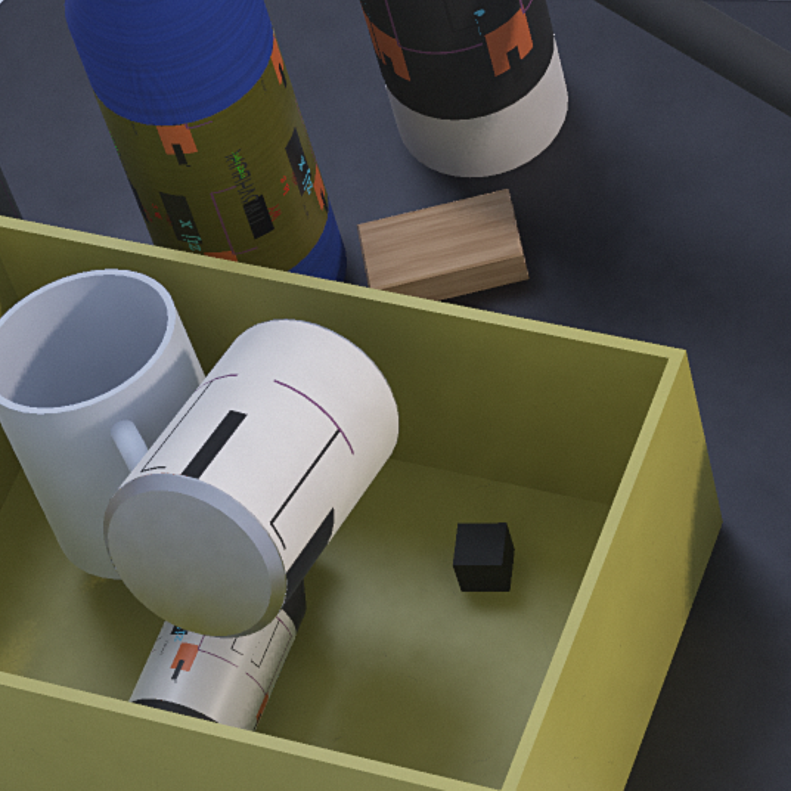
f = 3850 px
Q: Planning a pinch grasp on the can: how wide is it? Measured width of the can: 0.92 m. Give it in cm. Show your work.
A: 0.92 m can't be right, so I'll go by the picture.
Depth ≈ 141.9 cm
Edge pixels: (174, 418), (331, 536)
Apparent span = √((331 − 174)² + (536 − 418)²) = 196 px
Physical span = depth × apparent span / focal length = 141.9 × 196 / 3850 = 7.2 cm
